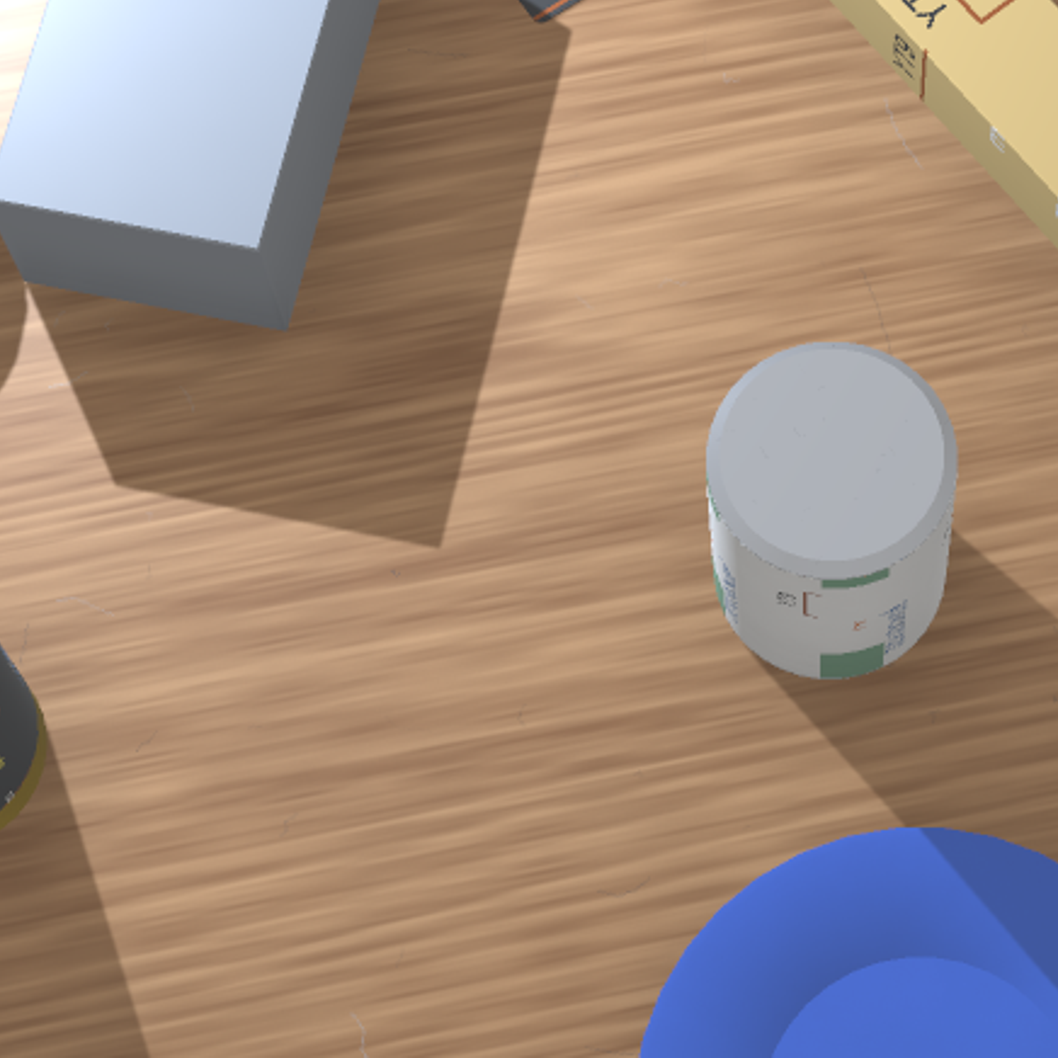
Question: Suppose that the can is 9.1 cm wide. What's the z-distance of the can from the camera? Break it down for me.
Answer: Actual span ~ 9.1 cm (given)
Endpoints: (709, 510), (952, 510)
Span in the image = 952 - 709 = 243 px
Focal length ~ 3670 px
Distance = focal length * actual span / span in the image = 3670 * 9.1 / 243 = 137.4 cm
